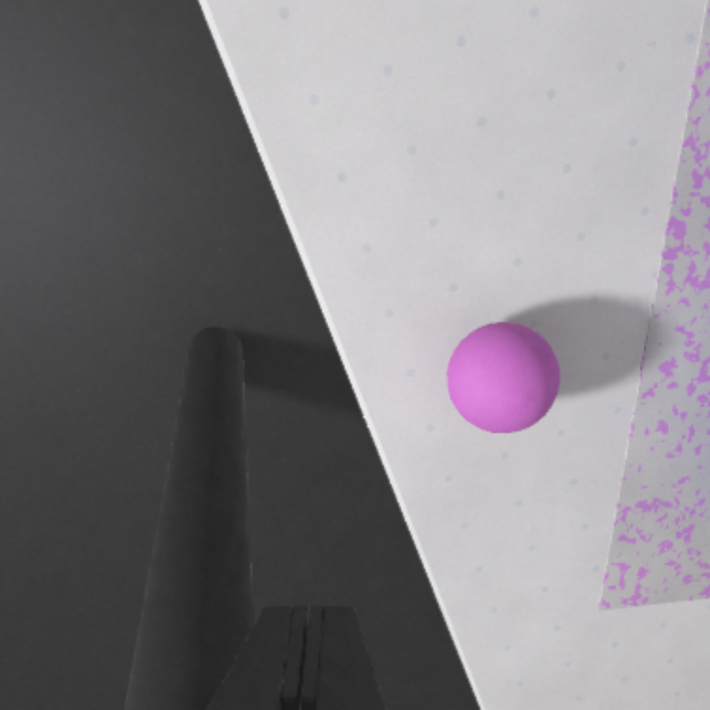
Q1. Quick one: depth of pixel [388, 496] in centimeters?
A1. Roughly 133.8 cm.

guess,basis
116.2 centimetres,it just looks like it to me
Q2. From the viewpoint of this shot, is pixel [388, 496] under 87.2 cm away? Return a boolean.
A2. False

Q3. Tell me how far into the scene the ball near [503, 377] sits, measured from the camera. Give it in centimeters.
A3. Roughly 24.9 cm.

